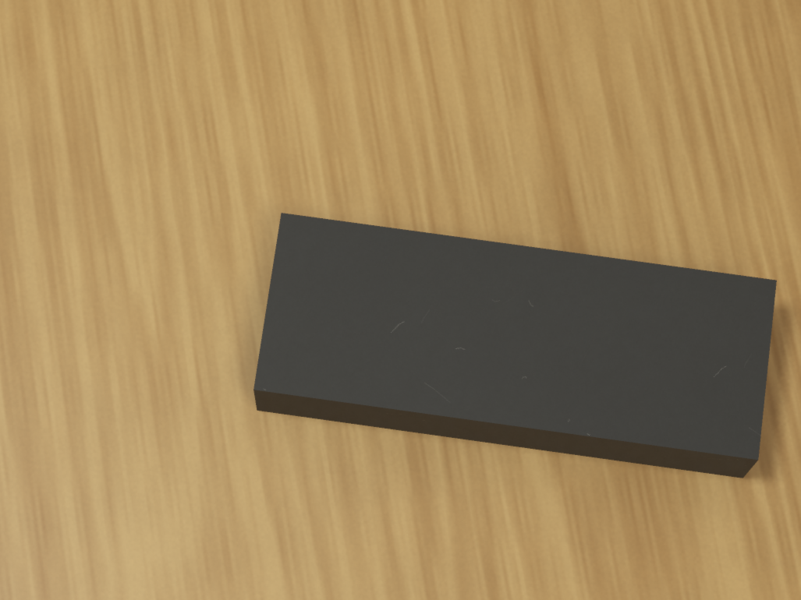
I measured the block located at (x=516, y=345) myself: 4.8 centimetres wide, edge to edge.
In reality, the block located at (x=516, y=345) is 4.8 centimetres wide.
